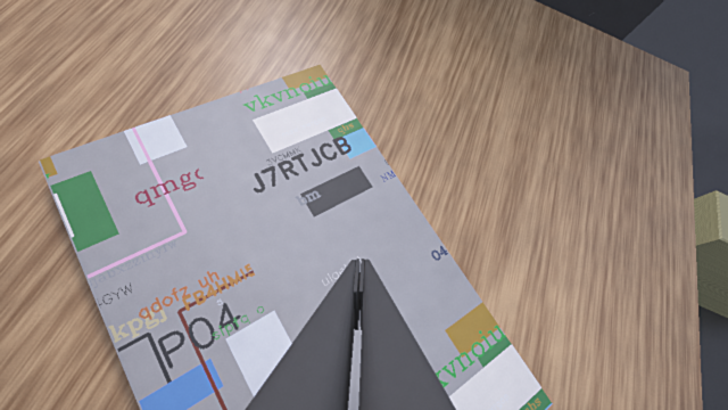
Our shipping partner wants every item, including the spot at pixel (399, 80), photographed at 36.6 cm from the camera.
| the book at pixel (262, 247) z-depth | 19.5 cm |
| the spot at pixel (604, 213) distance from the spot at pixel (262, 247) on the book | 24.2 cm |
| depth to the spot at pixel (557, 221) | 25.5 cm |
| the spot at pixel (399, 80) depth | 27.6 cm |
